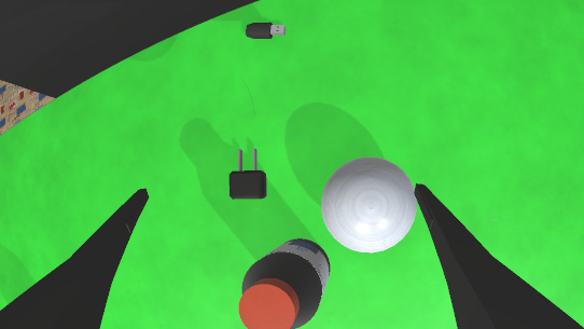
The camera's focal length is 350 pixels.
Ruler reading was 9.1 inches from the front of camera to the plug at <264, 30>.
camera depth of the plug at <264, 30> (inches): 9.1
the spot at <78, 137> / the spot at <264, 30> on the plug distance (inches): 7.4
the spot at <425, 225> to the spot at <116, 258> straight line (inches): 7.2
